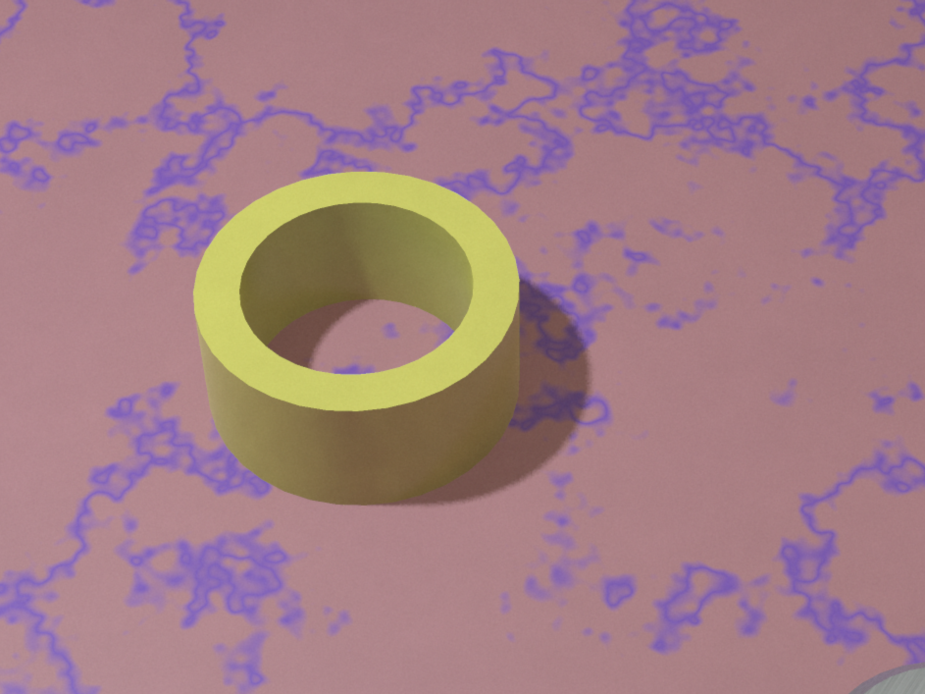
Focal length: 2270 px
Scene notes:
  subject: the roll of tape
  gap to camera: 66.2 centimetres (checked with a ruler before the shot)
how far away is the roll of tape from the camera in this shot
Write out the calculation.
Depth ≈ 66.2 cm (your figure)
There's nothing to calculate: the depth is 66.2 cm.
